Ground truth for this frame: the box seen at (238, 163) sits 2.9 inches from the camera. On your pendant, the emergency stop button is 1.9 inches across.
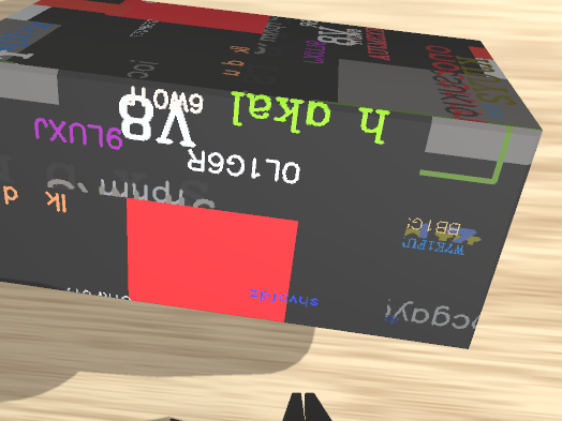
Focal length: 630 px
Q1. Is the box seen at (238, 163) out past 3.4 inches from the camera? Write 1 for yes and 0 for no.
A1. 0

